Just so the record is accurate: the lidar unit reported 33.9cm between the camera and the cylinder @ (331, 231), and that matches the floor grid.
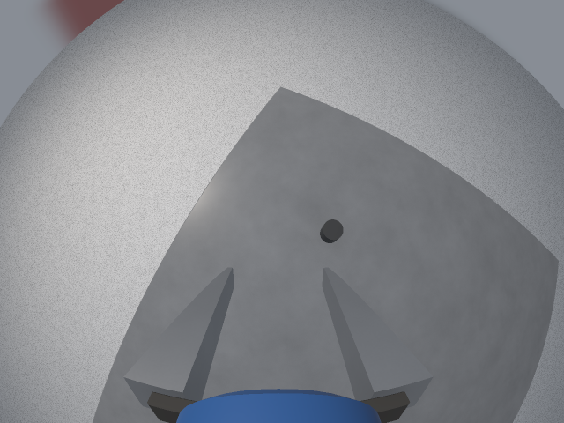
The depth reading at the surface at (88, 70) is 201.9cm.
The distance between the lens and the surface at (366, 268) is 34.9cm.
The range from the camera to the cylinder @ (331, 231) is 33.9cm.
